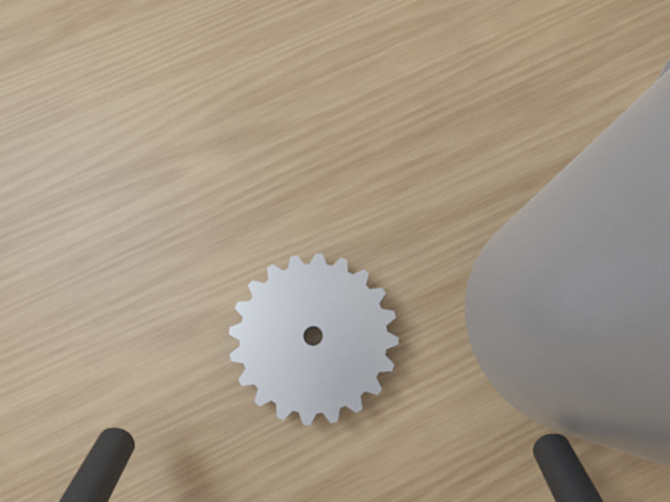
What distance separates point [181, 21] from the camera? 0.165 m
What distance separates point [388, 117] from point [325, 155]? 0.024 m
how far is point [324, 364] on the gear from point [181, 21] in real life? 0.124 m
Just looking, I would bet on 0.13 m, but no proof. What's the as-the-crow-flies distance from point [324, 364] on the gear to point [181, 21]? 0.124 m
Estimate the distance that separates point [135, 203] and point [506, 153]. 0.115 m
